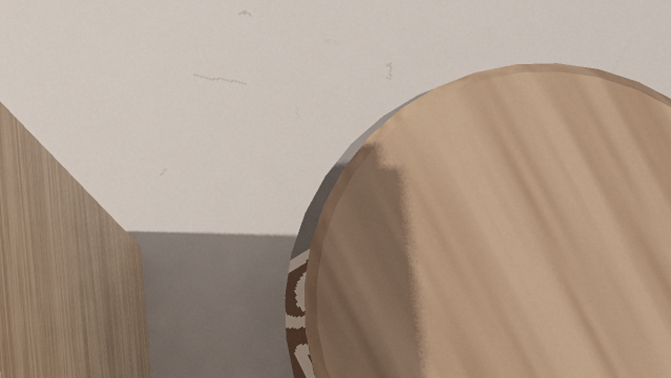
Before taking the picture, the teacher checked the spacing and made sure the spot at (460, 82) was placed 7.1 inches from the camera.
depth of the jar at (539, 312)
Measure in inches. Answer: About 6.9 inches.
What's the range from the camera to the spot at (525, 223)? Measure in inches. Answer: About 6.9 inches.
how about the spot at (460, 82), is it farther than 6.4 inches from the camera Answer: Yes.
